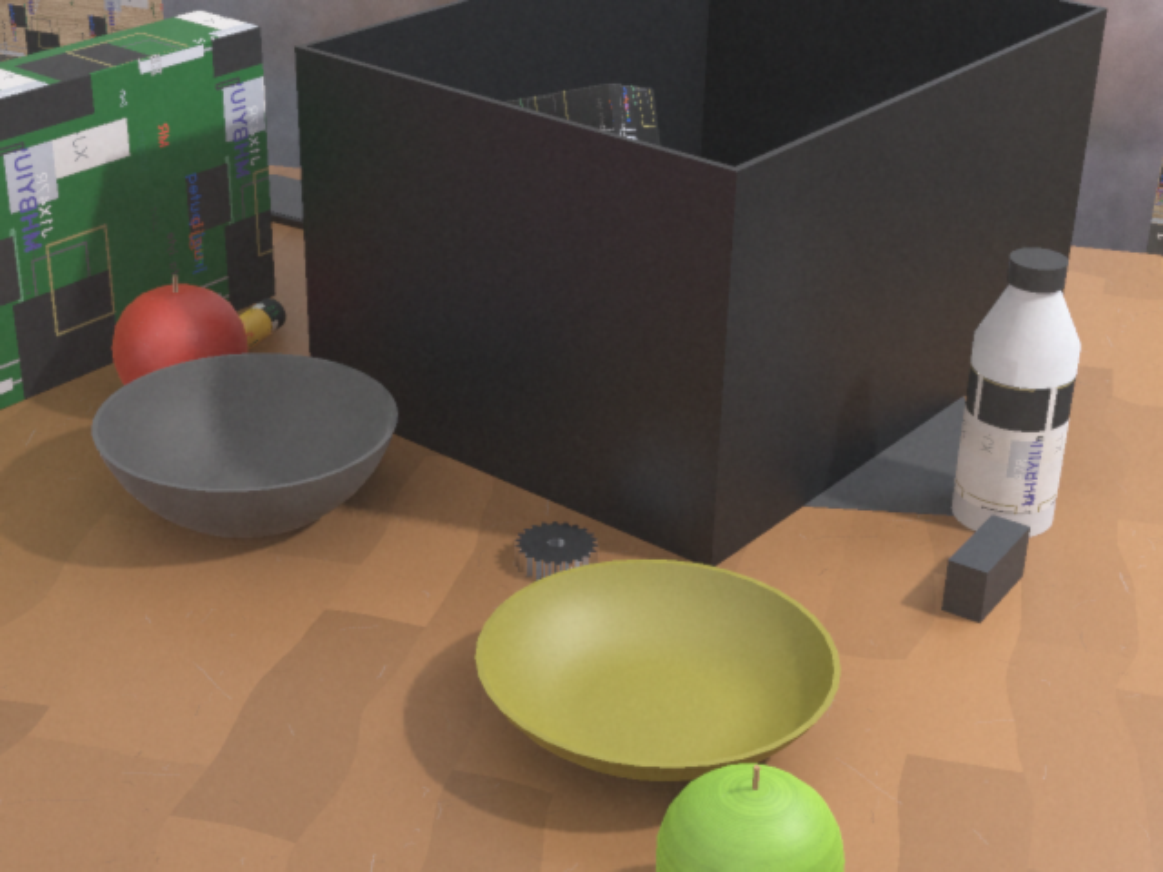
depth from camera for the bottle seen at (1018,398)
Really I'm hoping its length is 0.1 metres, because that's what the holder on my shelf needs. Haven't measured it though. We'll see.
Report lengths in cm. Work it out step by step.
Real size: about 14.6 cm
Opposite edges: (1002, 517), (1040, 249)
Apparent size = sqrt((1040 - 1002)^2 + (517 - 249)^2) = 271 px
Focal length: about 1890 px
Depth = focal length * real size / apparent size = 1890 * 14.6 / 271 = 101.8 cm
